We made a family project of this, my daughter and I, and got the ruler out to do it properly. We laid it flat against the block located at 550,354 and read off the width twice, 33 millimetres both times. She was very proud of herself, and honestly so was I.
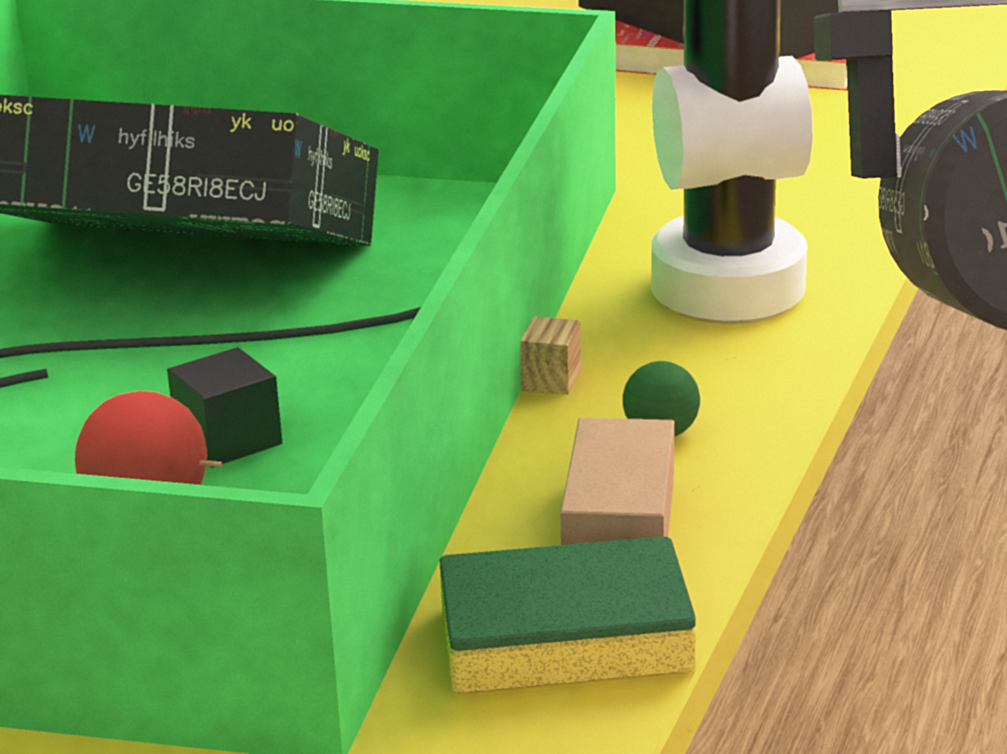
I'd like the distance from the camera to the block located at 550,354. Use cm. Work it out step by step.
Real size = 3.3 cm (given)
Edges: (521, 355), (580, 355)
Apparent size = 580 − 521 = 59 px
Focal length ≈ 2120 px
Distance = focal length × real size ÷ apparent size = 2120 × 3.3 ÷ 59 = 118.6 cm
